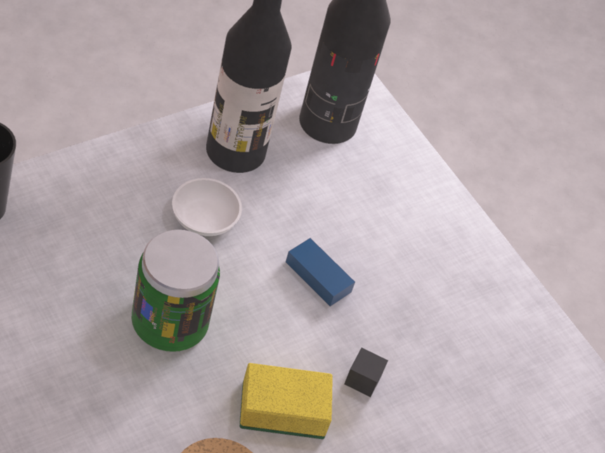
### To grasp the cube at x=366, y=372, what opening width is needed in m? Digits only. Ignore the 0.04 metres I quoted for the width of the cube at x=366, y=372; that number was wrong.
0.03

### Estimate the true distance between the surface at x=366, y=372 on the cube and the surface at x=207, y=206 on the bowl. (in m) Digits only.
0.29

